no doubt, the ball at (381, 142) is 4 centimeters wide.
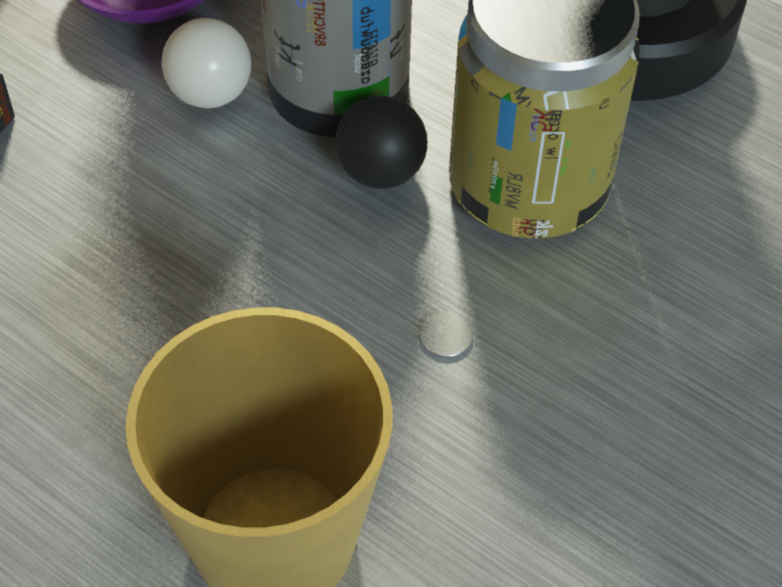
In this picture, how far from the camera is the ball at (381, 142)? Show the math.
Actual span ≈ 4.0 cm (as stated)
Edges: (336, 142), (427, 142)
Apparent span = 427 − 336 = 91 px
Focal length ≈ 1420 px
Depth = focal length × actual span / apparent span = 1420 × 4.0 / 91 = 62.4 cm
